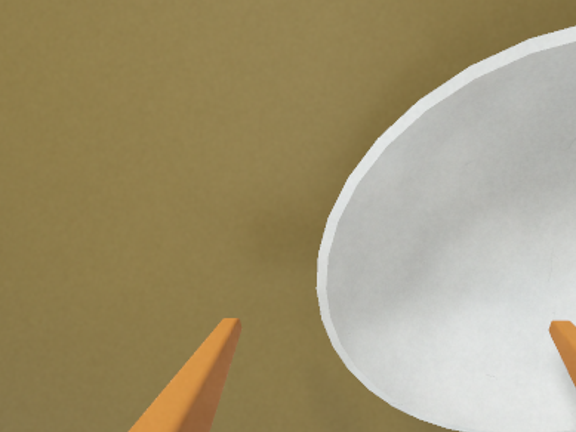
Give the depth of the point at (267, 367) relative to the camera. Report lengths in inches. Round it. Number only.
7
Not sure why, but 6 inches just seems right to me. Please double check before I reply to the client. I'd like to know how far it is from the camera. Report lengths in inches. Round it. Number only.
7
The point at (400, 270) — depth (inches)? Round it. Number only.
5
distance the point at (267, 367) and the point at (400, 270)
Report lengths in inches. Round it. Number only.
4
